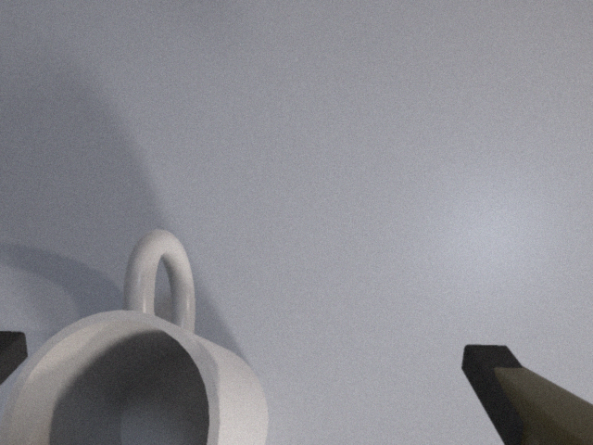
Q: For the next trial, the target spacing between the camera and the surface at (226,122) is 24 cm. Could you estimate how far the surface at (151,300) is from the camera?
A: about 17.2 cm
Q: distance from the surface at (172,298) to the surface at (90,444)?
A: about 6.1 cm
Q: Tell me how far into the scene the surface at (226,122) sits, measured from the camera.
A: about 26.9 cm
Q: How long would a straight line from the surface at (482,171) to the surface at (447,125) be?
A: about 2.8 cm
